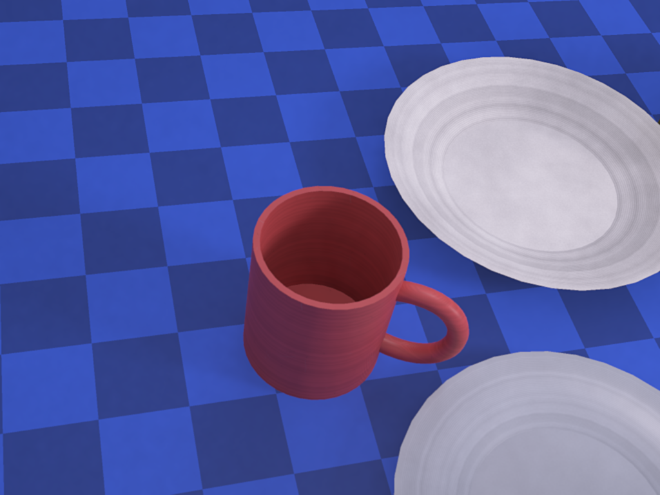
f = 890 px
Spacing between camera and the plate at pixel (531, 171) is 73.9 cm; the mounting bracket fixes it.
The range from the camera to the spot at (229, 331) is 60.9 cm.
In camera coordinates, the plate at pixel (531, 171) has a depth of 73.9 cm.
